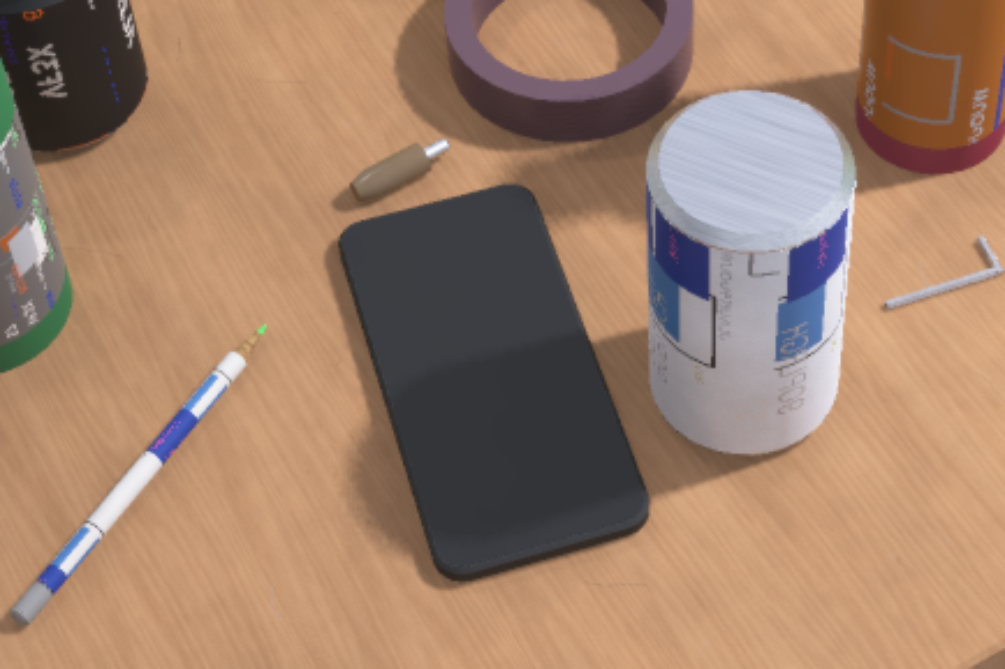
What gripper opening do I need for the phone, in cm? Something like 7.4 centimeters.
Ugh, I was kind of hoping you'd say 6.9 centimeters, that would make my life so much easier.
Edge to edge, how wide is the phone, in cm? It's about 7.4 centimeters across.
